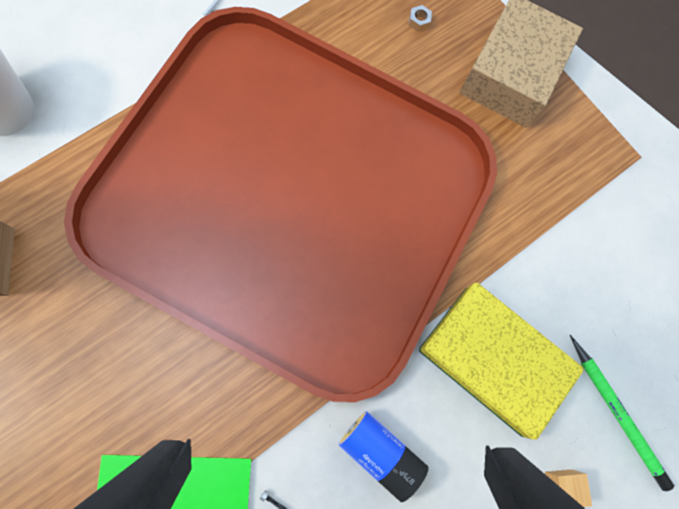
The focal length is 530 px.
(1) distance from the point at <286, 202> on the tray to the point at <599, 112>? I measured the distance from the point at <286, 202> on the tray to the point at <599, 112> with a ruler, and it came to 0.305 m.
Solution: 0.305 m.
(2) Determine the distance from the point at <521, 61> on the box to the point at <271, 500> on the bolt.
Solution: 0.41 m.
